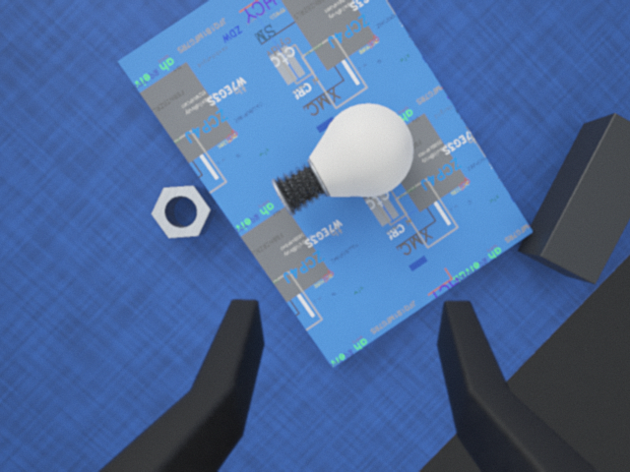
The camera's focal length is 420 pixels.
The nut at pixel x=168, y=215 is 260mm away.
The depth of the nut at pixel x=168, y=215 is 260mm.
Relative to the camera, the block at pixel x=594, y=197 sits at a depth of 229mm.
